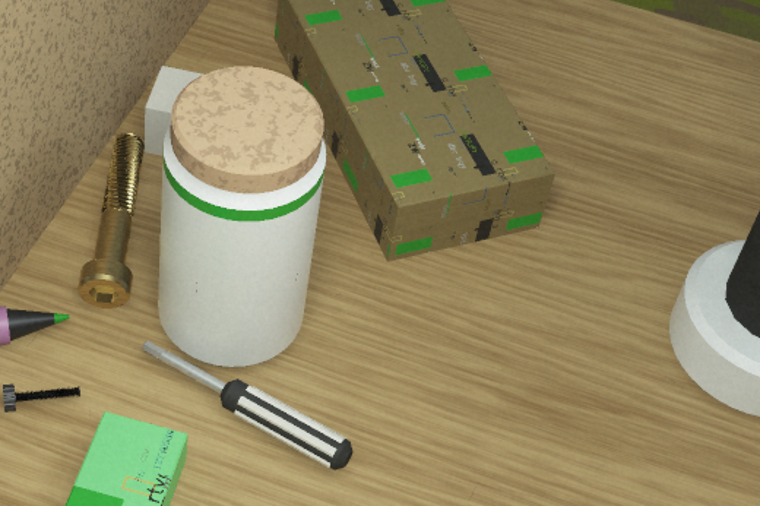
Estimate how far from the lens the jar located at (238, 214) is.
Roughly 61.5 cm from the viewpoint.
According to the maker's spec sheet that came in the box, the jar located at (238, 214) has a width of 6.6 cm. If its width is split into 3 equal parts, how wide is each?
It works out to 2.2 cm.
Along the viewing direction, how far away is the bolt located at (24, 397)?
The depth is 67.5 cm.
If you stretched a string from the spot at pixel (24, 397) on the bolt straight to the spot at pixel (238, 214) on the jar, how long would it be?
13.8 cm
